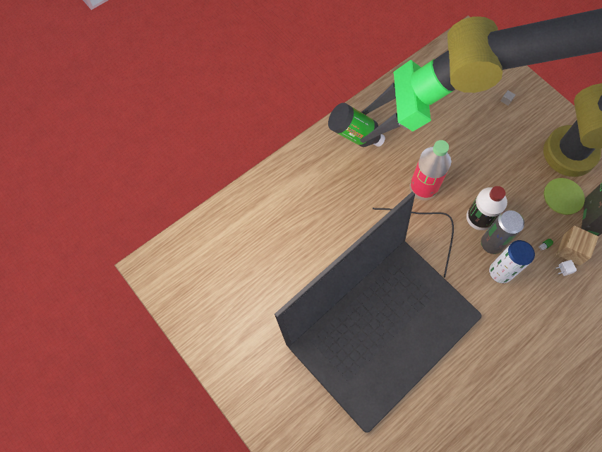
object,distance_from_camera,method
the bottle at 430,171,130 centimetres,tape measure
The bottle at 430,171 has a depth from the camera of 130 centimetres.
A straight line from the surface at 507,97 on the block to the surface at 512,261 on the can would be 52.6 centimetres long.
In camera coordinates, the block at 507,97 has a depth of 152 centimetres.
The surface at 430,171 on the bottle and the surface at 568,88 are 184.7 centimetres apart.
